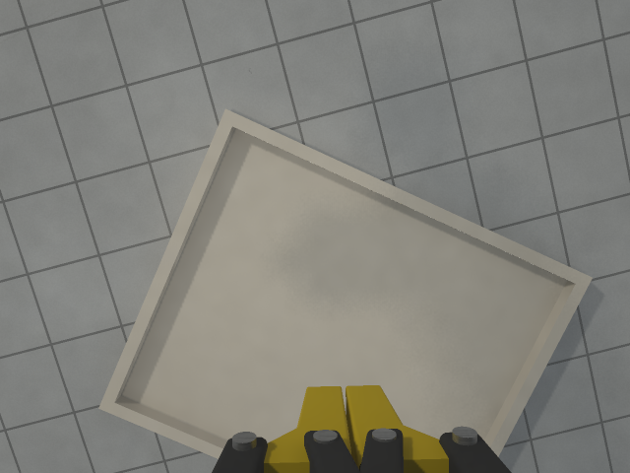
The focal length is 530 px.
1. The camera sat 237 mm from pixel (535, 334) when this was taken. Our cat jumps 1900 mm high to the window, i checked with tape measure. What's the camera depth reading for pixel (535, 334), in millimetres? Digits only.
237
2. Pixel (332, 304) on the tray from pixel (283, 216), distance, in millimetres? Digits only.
44
